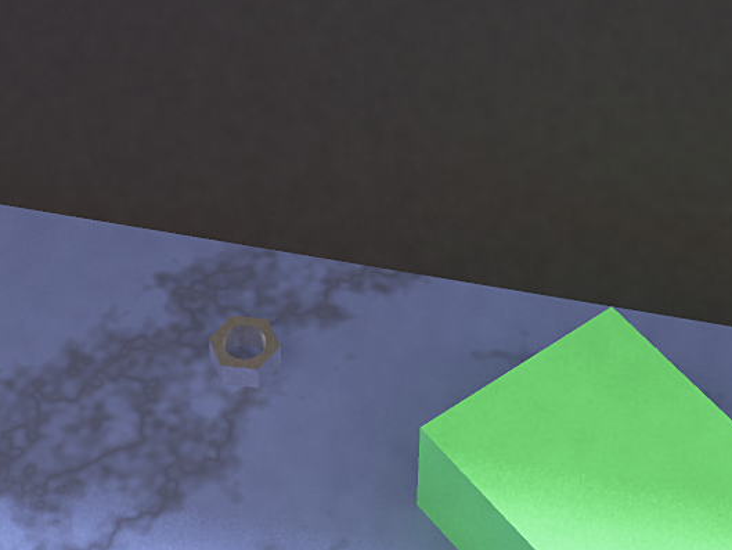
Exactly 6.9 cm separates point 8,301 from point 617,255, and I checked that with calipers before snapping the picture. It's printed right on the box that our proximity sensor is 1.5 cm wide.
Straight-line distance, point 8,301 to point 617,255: 6.9 cm.
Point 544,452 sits 21.5 cm from the camera.
